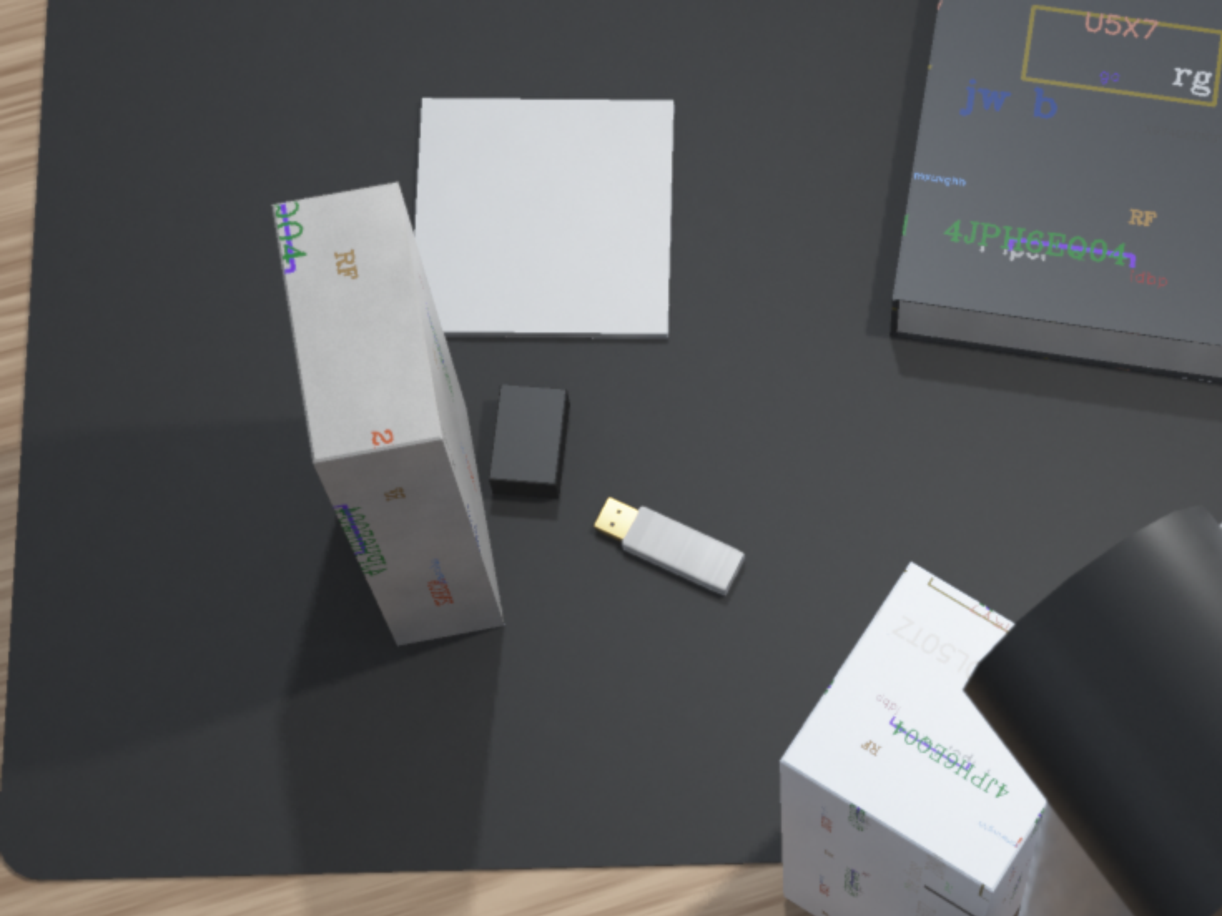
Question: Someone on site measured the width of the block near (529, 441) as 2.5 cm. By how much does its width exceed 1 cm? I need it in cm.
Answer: 1.5

